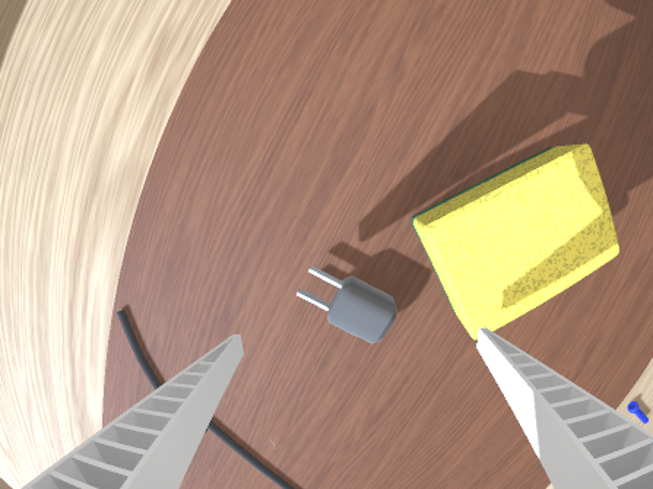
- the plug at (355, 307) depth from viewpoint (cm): 14.6
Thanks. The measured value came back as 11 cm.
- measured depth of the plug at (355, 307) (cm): 11
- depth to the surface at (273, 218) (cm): 12.4
